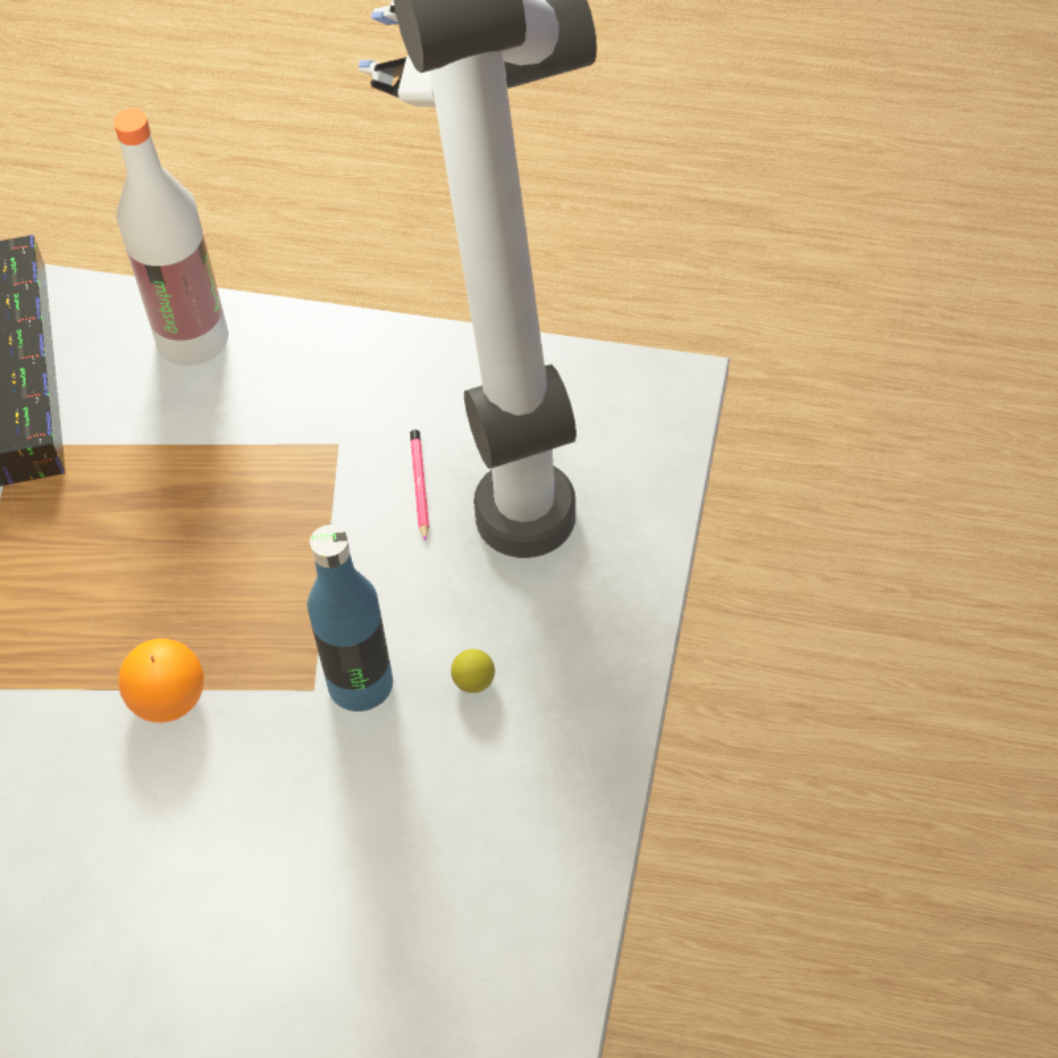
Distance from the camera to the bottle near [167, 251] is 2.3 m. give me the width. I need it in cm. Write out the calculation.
Depth = 230.0 cm (given)
Opposite edges: (126, 247), (199, 226)
Apparent size = sqrt((199 - 126)**2 + (247 - 226)**2) = 76 px
Focal length ~ 1800 px
Actual size = depth * apparent size / focal length = 230.0 * 76 / 1800 = 9.7 cm
